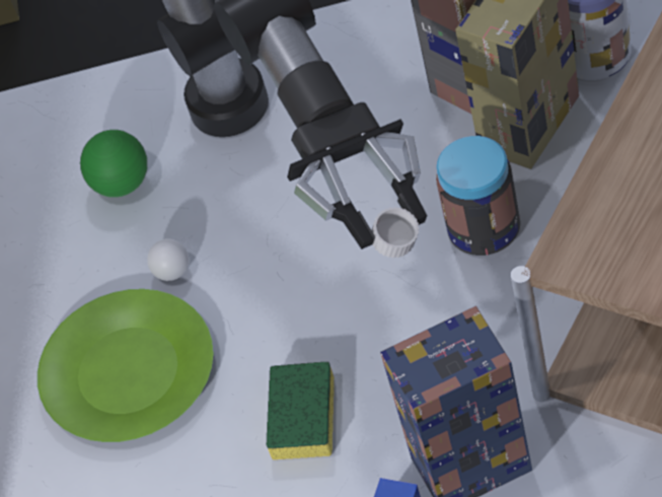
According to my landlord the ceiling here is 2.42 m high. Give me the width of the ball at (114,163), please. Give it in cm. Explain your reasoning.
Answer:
Depth ~ 199.4 cm
Edge pixels: (80, 163), (147, 163)
Size in pixels = 147 - 80 = 67 px
Focal length ~ 2050 px
Actual size = depth * size in pixels / focal length = 199.4 * 67 / 2050 = 6.5 cm
